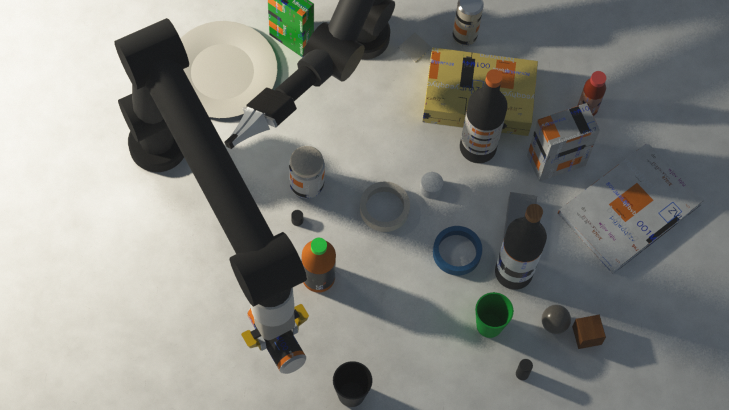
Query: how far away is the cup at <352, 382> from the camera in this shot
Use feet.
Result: 9.4 feet
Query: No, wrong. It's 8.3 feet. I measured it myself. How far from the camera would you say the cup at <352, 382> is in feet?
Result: 8.3 feet
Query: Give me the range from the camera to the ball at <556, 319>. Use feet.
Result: 8.3 feet
